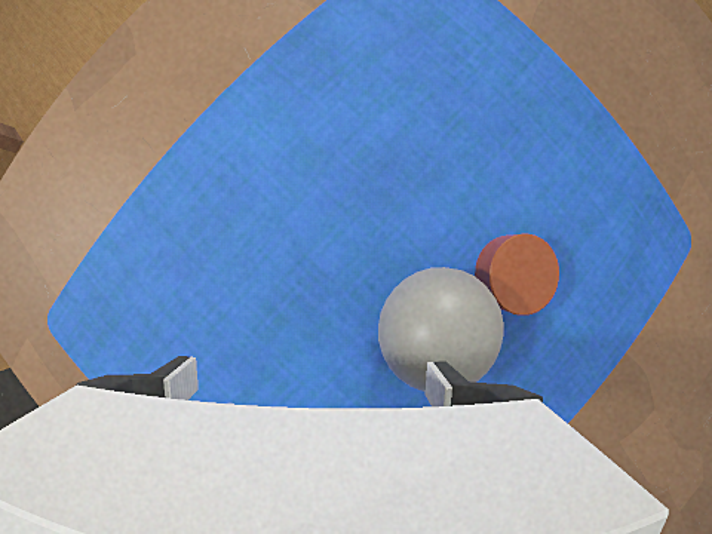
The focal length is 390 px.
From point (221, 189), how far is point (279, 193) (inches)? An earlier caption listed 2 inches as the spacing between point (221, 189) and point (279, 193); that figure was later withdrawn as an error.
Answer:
1.4
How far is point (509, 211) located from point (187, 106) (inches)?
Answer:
8.6
